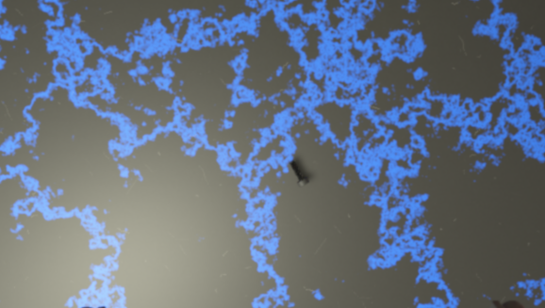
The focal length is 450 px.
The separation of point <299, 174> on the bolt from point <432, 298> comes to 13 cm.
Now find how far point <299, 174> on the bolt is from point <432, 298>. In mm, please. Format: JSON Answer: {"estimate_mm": 130}
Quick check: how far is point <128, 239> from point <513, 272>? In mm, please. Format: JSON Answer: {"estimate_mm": 269}
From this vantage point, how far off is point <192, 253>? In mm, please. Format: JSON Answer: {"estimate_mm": 316}
